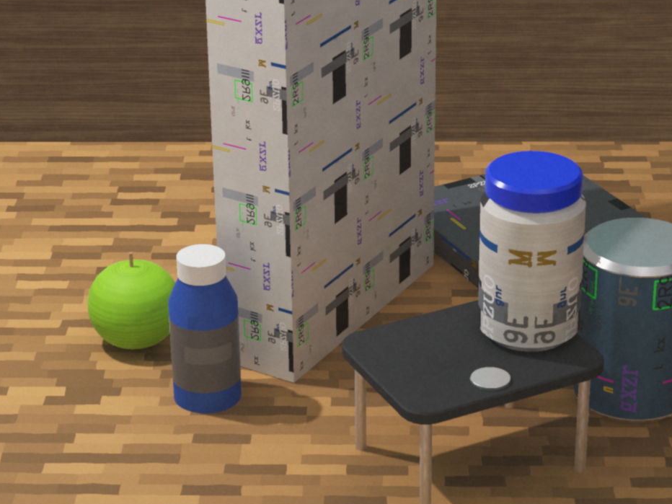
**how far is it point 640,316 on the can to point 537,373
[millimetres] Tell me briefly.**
Straight-line distance, point 640,316 on the can to point 537,373: 92 mm.

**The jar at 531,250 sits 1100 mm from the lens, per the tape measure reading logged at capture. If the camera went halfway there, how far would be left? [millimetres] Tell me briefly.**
That comes to 550 mm.

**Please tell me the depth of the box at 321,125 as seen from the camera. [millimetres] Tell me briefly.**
Seen from the camera, the box at 321,125 lies at a depth of 1203 mm.

